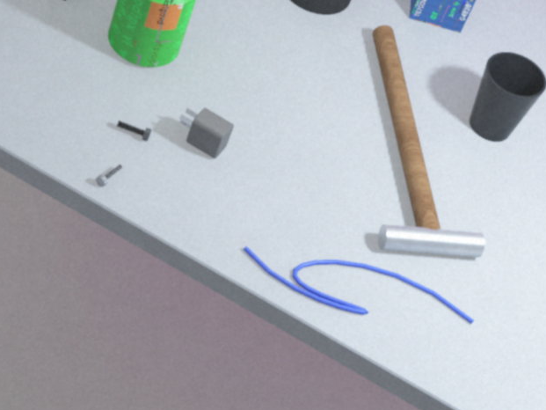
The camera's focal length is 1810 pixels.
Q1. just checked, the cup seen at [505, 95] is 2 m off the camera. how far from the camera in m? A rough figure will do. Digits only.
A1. 2

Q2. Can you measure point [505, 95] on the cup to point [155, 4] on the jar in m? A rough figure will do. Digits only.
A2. 0.4

